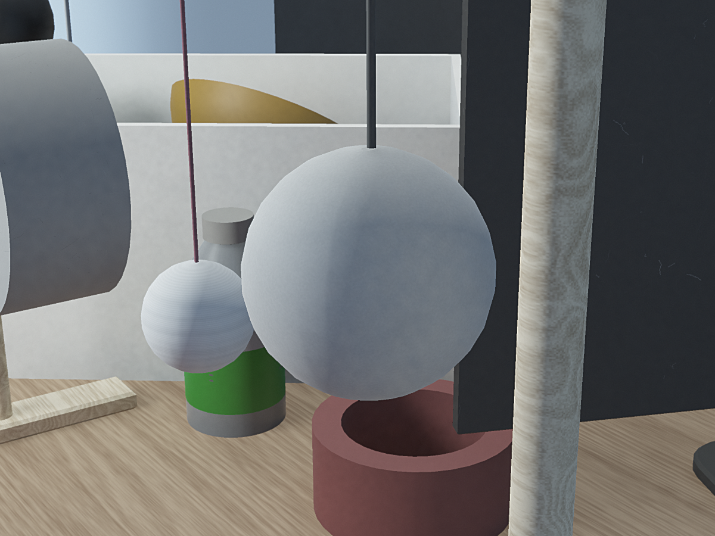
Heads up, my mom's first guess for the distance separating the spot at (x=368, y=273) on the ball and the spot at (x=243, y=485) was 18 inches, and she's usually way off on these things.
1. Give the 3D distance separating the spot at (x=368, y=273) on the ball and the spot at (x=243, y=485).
Around 15.4 inches.
